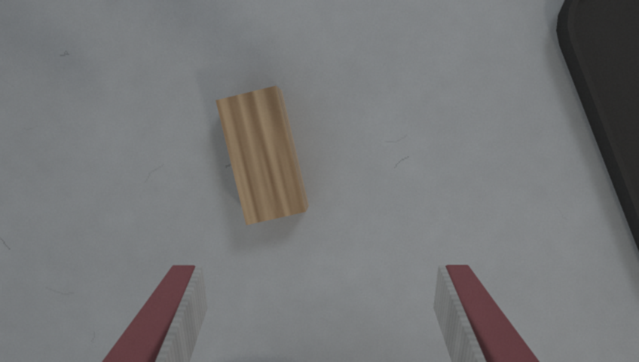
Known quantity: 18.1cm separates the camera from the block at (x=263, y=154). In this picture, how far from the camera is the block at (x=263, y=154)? 18.1cm
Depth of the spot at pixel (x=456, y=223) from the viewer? about 19.6cm
